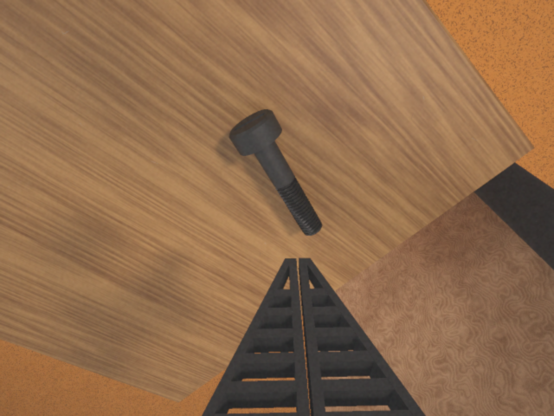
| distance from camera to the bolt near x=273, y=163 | 24.3 cm |
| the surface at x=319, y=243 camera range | 32.5 cm |
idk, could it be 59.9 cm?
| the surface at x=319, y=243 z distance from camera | 32.5 cm |
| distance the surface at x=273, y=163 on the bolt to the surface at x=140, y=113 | 11.3 cm |
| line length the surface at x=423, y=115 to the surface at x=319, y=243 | 15.1 cm |
